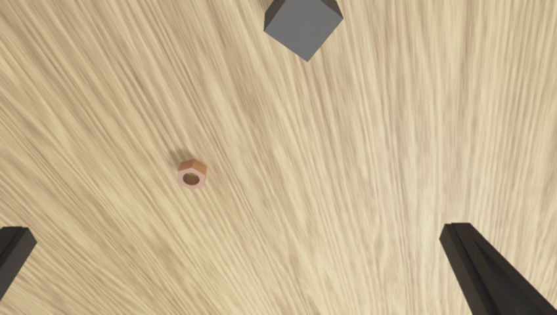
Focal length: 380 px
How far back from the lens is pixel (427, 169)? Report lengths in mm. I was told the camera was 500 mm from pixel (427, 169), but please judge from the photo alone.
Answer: 374 mm
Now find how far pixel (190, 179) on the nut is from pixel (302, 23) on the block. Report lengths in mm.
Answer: 196 mm
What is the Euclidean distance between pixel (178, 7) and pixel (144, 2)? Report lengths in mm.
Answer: 25 mm
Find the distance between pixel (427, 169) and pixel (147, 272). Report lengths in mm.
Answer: 359 mm
